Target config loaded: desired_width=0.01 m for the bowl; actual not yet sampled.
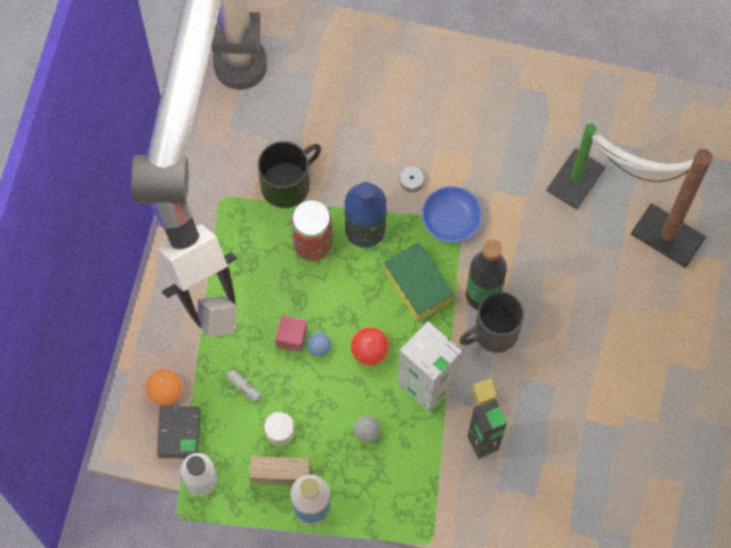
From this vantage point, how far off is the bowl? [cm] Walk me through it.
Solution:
True size ≈ 10.1 cm
Opposite edges: (422, 214), (481, 214)
Size in the image = 481 − 422 = 59 px
Focal length ≈ 1880 px
Distance from the camera = focal length × true size / size in the image = 1880 × 10.1 / 59 = 321.8 cm
